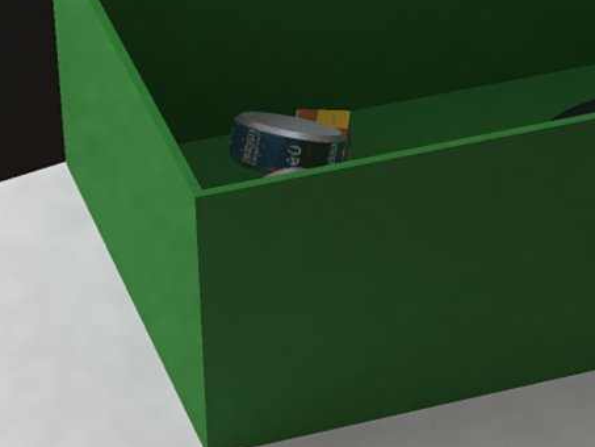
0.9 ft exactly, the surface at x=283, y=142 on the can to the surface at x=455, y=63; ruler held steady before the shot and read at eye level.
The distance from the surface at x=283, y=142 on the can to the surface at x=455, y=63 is 0.9 ft.
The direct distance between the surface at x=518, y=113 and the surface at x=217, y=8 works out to 0.8 ft.
